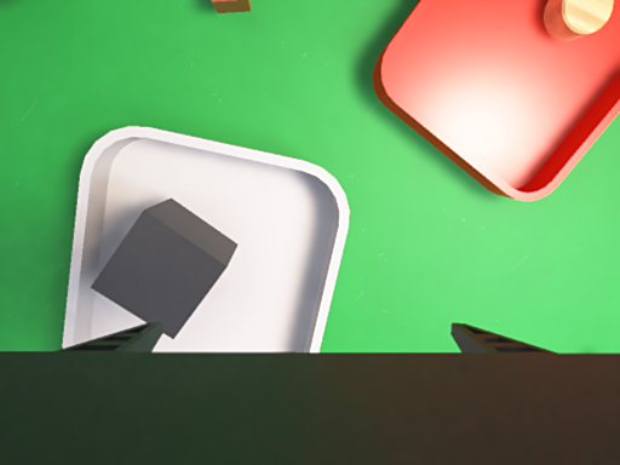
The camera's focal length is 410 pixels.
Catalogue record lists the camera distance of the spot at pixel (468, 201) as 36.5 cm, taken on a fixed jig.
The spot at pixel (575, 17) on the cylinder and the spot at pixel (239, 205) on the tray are 30.2 cm apart.
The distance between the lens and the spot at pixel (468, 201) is 36.5 cm.
